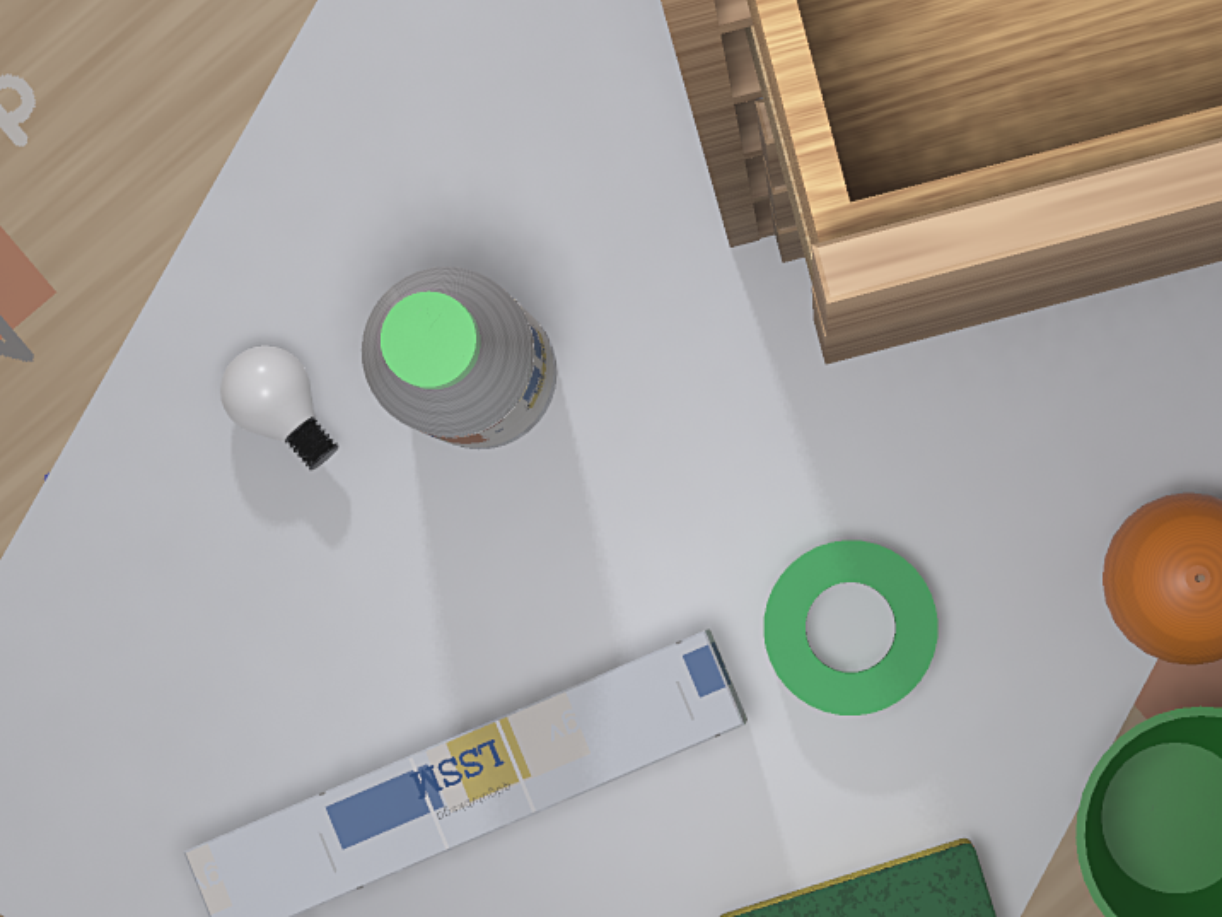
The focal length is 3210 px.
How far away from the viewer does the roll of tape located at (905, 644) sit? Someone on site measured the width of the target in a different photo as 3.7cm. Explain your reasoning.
Actual span ≈ 6.1 cm
Opposite edges: (789, 566), (912, 689)
Apparent span = √((912 - 789)² + (689 - 566)²) = 174 px
Distance from the camera = focal length · actual span / apparent span = 3210 · 6.1 / 174 = 112.5 cm
